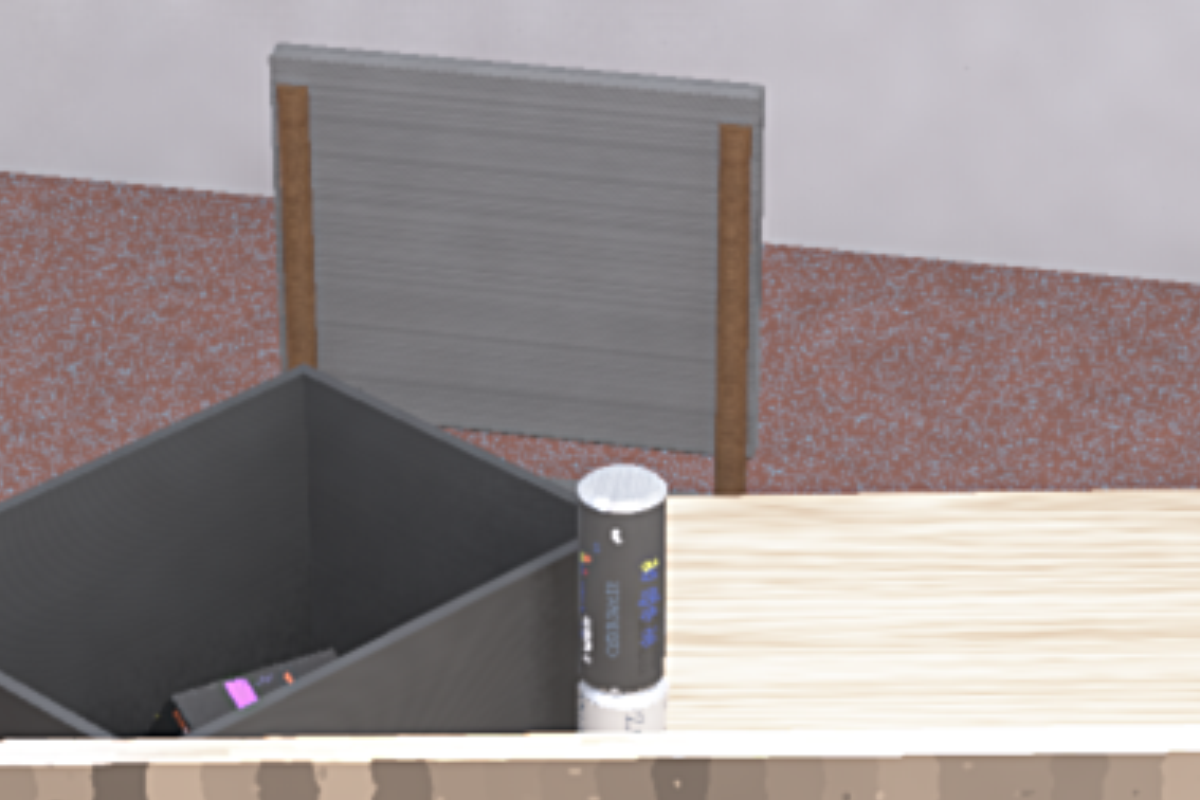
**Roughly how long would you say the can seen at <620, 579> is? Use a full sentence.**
The longest visible dimension of the can seen at <620, 579> is 0.5 ft.

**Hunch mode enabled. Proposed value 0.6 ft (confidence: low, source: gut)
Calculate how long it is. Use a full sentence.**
The longest visible dimension of the can seen at <620, 579> is 0.5 ft.

